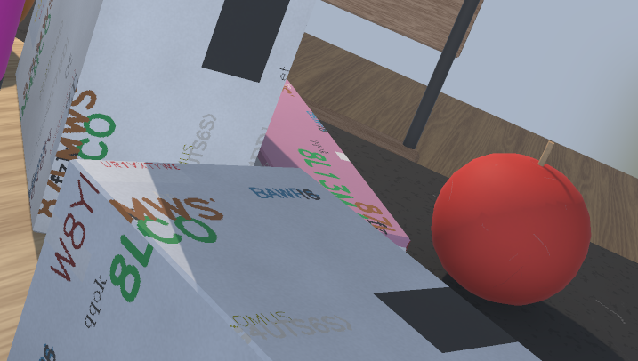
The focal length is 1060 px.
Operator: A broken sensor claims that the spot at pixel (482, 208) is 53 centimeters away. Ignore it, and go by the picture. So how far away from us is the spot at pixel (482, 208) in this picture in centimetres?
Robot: 40.5
